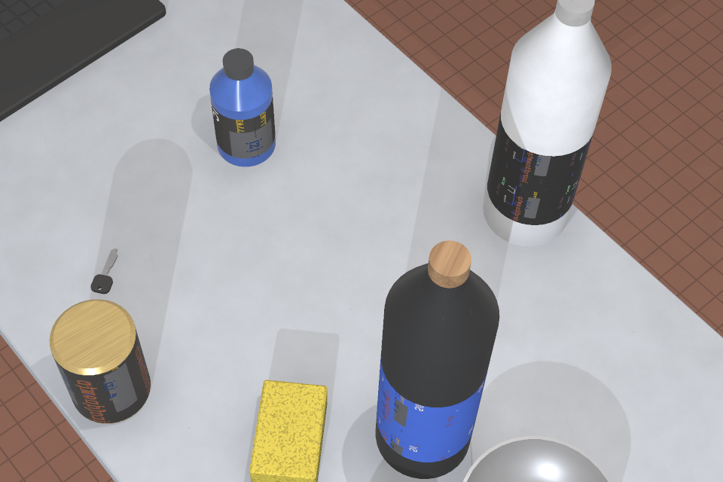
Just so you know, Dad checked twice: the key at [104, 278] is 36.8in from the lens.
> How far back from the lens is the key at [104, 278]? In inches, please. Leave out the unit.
36.8
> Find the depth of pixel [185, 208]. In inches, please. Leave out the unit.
38.3
